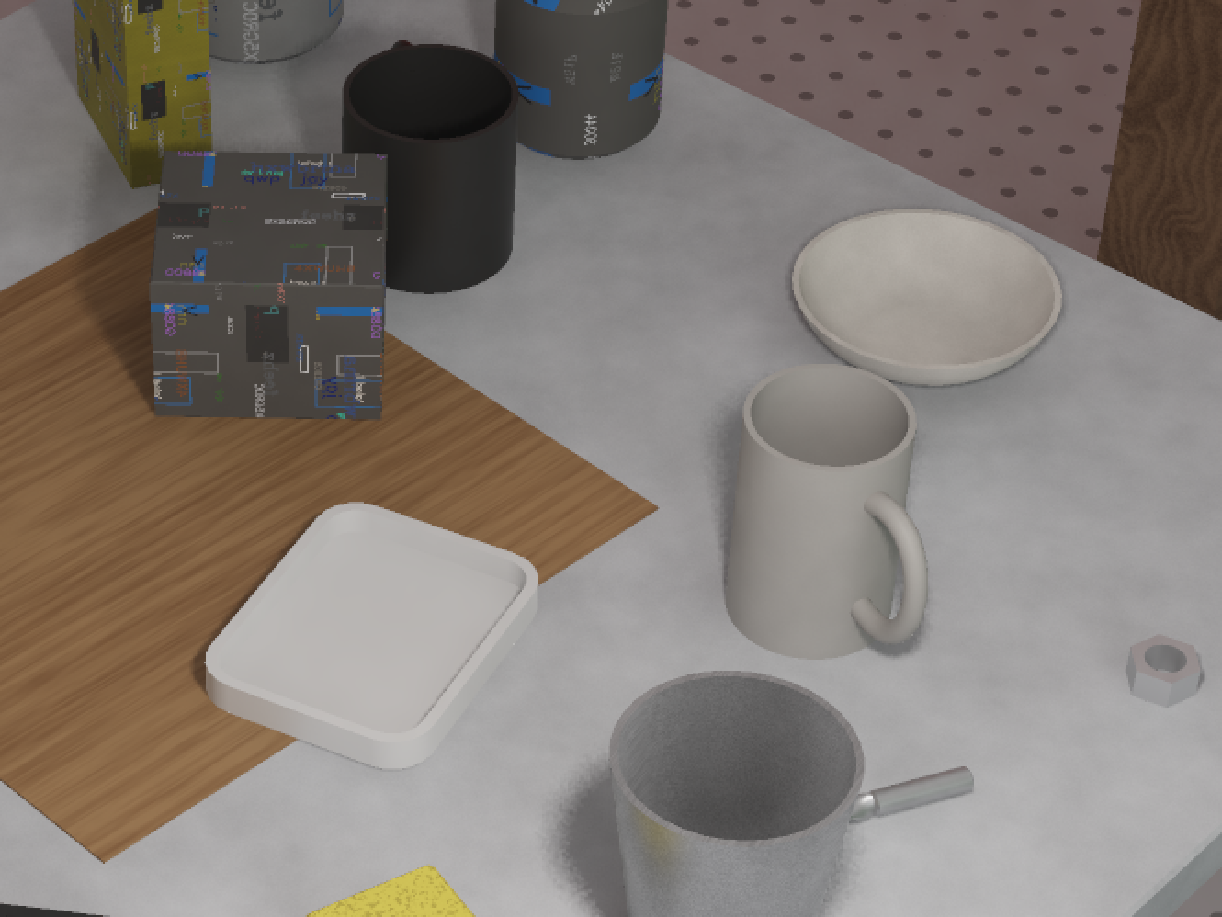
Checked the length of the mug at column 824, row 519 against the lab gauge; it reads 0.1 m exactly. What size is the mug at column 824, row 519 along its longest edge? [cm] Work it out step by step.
Physical size ≈ 10.0 cm (from the question)
There's nothing to calculate: the length is 10.0 cm.
